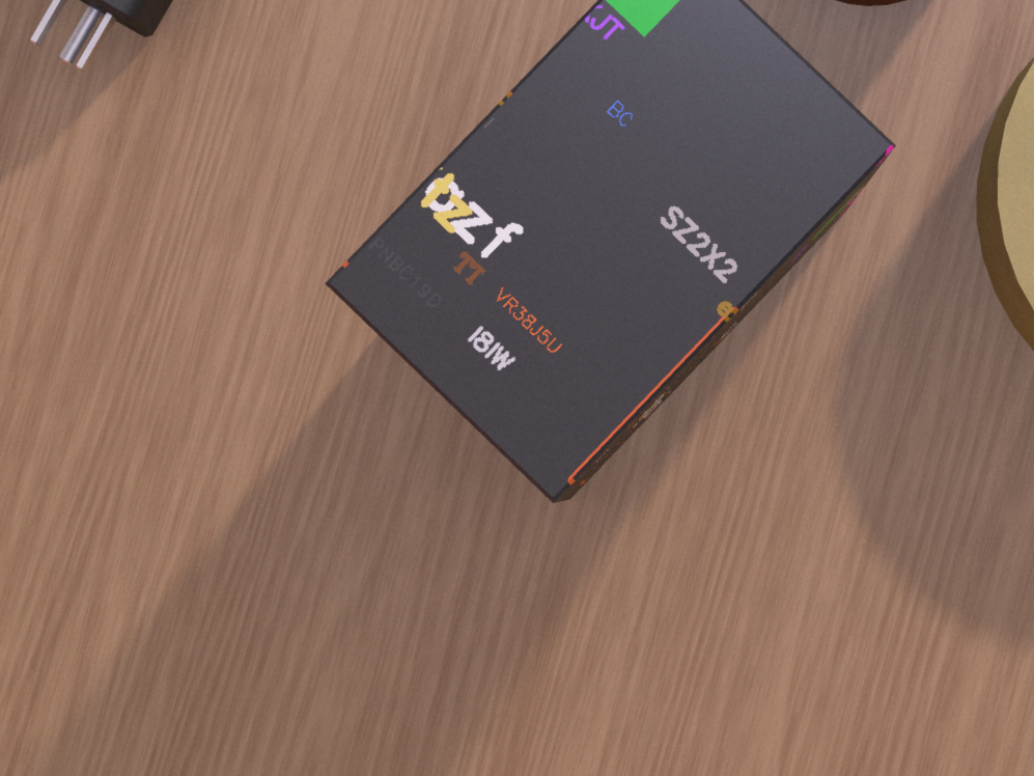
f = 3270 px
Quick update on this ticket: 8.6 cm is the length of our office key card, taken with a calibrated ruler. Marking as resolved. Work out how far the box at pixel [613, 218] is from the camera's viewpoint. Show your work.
Physical span: about 9.7 cm
Edges: (443, 395), (784, 40)
Span in pixels = sqrt((784 - 443)^2 + (395 - 40)^2) = 492 px
Depth = focal length * physical span / span in pixels = 3270 * 9.7 / 492 = 64.5 cm
